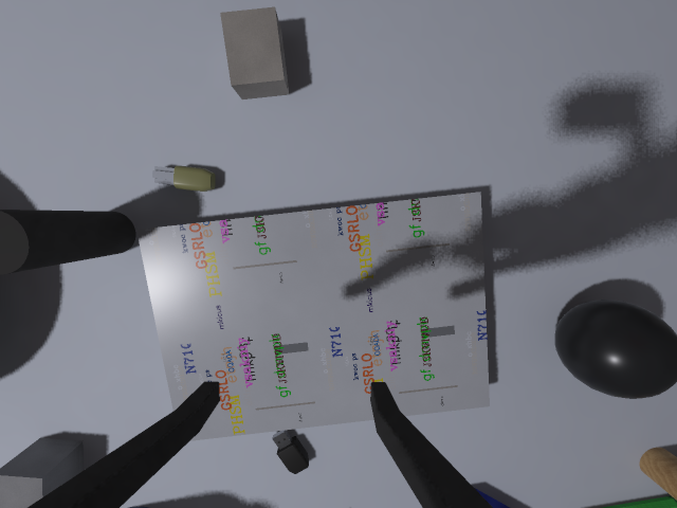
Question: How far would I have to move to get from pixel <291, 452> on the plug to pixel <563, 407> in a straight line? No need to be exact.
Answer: 9 inches

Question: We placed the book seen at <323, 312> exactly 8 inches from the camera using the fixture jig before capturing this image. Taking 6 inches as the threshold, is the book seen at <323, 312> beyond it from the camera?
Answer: Yes

